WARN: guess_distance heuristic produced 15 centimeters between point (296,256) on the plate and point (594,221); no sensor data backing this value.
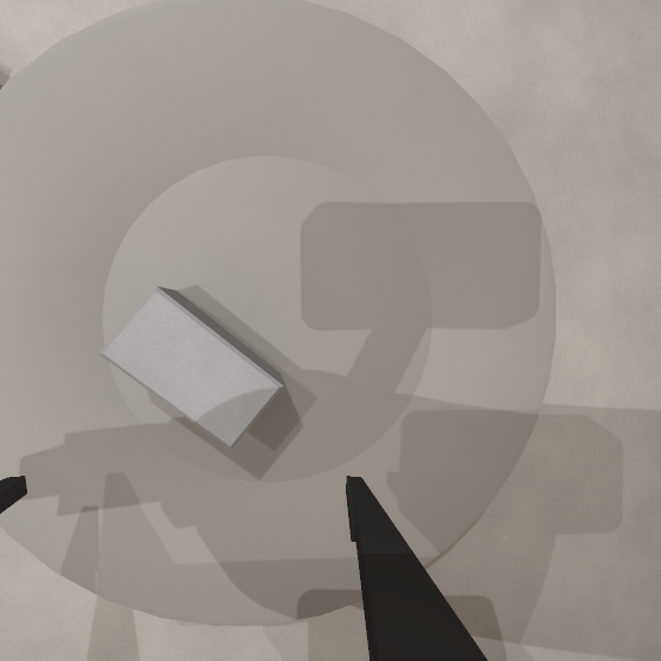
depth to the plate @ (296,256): 14.3 centimeters
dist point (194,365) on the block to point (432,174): 11.1 centimeters
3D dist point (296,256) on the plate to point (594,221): 13.7 centimeters
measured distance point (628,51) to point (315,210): 16.2 centimeters
